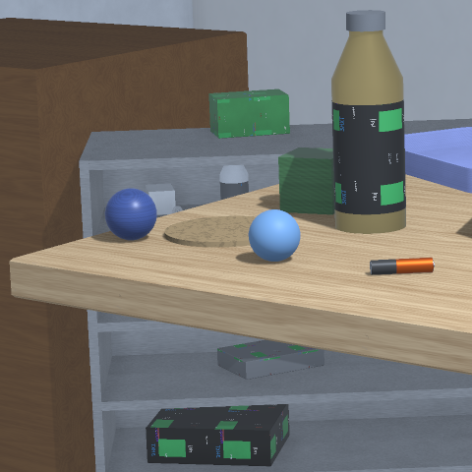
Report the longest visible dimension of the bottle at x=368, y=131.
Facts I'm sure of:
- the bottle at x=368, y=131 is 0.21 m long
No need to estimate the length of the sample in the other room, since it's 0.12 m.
0.21 m.
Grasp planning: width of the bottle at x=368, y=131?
0.07 m.
